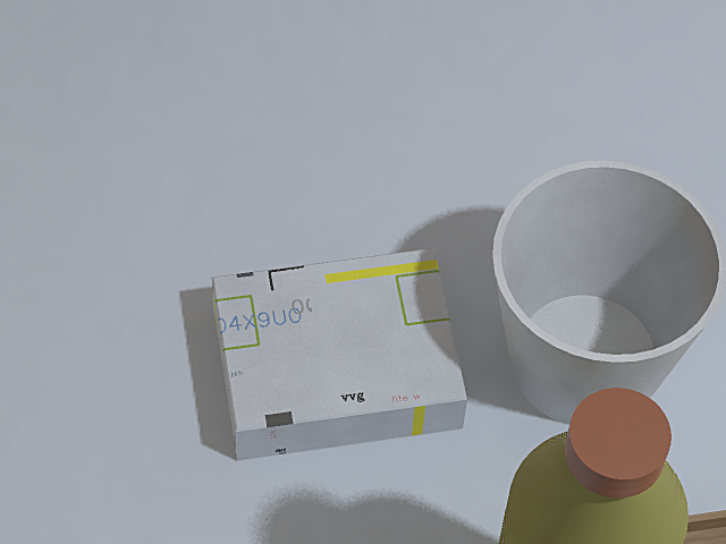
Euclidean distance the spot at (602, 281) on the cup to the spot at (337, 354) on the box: 11.3cm.
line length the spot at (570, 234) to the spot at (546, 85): 10.8cm.
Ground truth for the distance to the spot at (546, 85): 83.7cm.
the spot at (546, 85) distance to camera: 83.7cm.
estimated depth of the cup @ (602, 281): 77.9cm.
